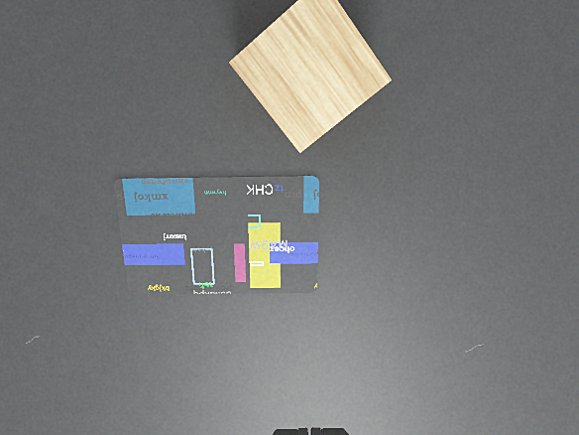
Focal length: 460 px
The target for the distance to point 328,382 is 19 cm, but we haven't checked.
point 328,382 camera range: 22.5 cm
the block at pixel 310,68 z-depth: 14.5 cm
